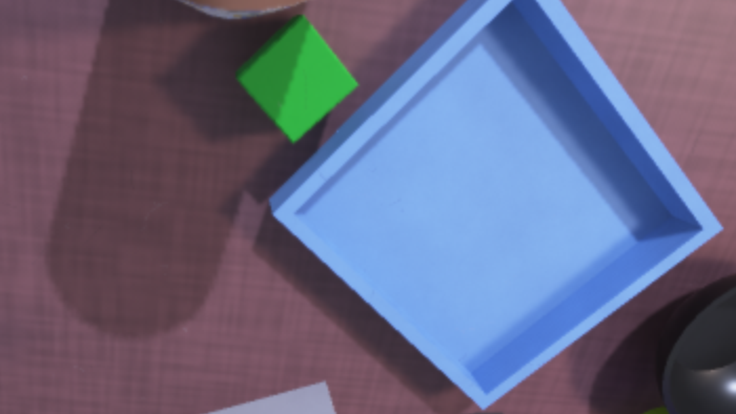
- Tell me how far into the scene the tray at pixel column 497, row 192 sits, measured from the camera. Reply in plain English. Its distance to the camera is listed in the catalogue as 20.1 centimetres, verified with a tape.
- In camera coordinates, the tray at pixel column 497, row 192 has a depth of 20.1 centimetres.
